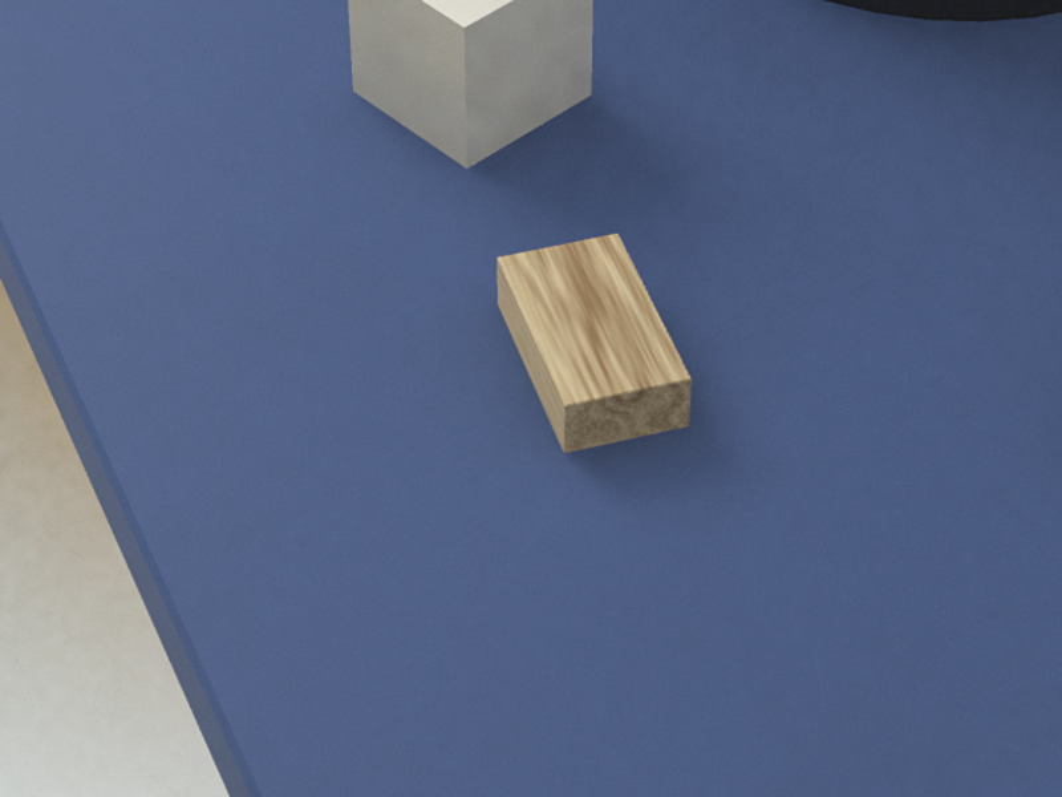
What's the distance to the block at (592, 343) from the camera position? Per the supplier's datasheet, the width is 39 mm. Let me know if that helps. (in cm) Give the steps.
Actual span ≈ 3.9 cm (as stated)
Opposite edges: (527, 371), (657, 313)
Span in pixels = √((657 - 527)² + (371 - 313)²) = 142 px
Focal length ≈ 2830 px
Depth = focal length × actual span / span in pixels = 2830 × 3.9 / 142 = 77.7 cm
